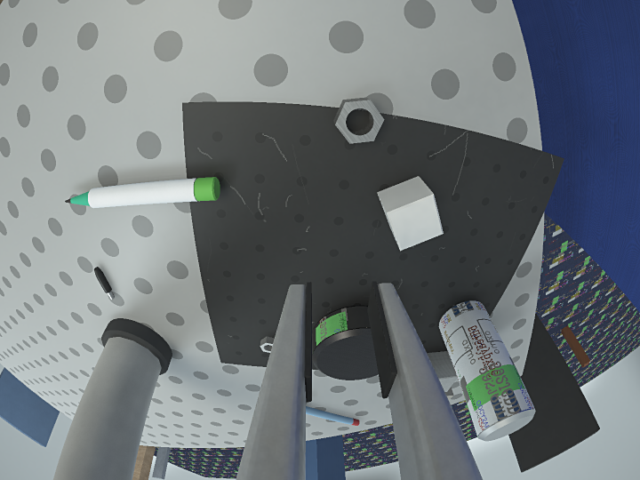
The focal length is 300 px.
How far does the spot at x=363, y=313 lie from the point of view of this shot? I'd say 10.1in.
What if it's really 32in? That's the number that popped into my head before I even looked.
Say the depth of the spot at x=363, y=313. The depth is 10.1in.
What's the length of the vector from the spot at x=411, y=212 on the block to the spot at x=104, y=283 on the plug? 11.1in or so.
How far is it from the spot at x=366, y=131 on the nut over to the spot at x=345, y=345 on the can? 6.8in or so.
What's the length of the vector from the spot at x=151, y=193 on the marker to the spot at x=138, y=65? Around 3.5in, point to point.
